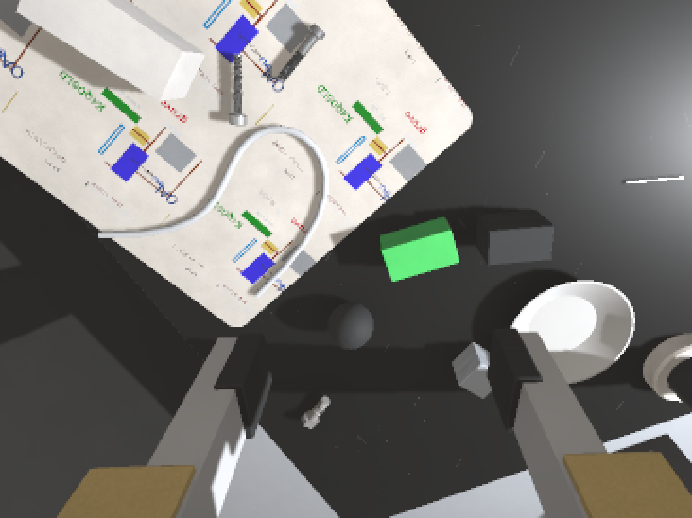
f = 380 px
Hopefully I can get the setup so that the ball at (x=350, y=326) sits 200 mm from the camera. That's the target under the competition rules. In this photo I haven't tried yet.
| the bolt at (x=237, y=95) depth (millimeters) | 329 |
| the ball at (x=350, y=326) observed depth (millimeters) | 389 |
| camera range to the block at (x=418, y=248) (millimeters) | 356 |
